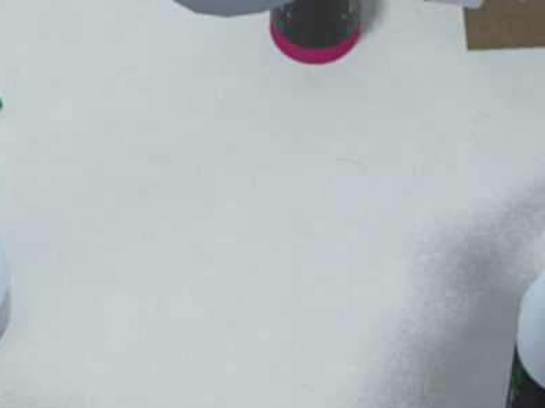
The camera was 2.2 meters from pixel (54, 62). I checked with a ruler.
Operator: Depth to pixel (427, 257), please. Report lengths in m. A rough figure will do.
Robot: 2.1 meters from the camera.
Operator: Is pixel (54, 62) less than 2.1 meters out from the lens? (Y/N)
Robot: N.
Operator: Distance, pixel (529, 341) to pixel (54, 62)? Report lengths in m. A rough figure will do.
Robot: I get 0.4 meters.
